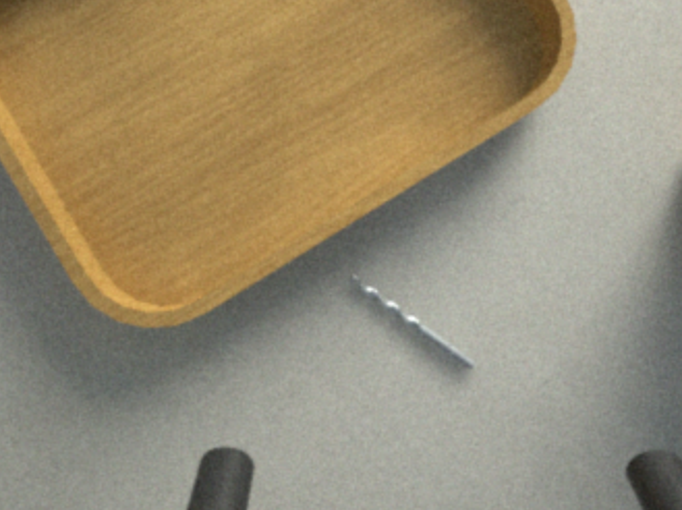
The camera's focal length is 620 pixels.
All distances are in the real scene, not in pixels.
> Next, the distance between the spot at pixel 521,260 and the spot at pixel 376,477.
9.3cm
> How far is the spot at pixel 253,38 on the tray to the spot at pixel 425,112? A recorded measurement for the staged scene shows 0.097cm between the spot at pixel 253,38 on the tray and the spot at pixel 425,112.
Roughly 6.8cm. The 0.097cm figure must have the wrong number or unit.
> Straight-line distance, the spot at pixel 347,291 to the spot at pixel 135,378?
8cm
